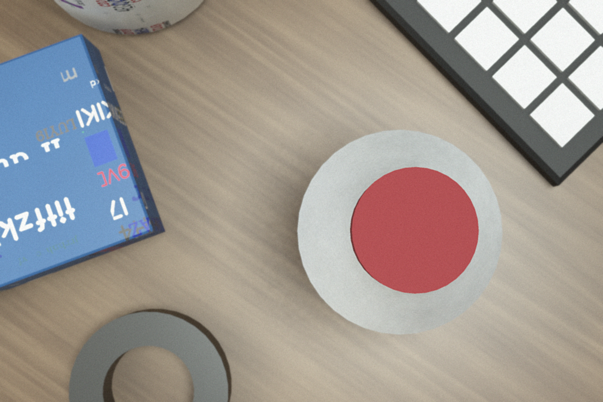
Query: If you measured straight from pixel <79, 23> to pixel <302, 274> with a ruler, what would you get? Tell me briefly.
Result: approx 124mm
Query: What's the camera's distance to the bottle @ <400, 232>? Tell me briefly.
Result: Looks like 275mm.
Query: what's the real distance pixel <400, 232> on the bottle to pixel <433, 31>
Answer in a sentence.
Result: They're about 158mm apart.
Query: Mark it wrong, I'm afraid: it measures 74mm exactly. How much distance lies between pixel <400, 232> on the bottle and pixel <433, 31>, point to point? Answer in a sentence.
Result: I get 74mm.
